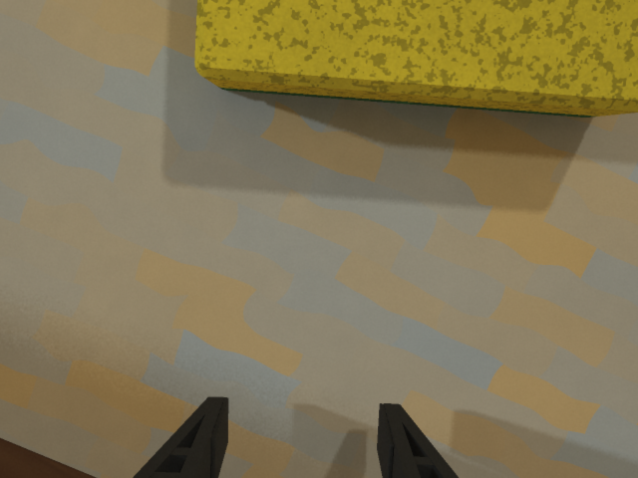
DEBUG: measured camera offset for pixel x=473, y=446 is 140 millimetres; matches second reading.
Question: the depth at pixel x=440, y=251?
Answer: Approximately 133 millimetres

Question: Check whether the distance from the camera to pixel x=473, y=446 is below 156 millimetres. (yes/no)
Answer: Yes

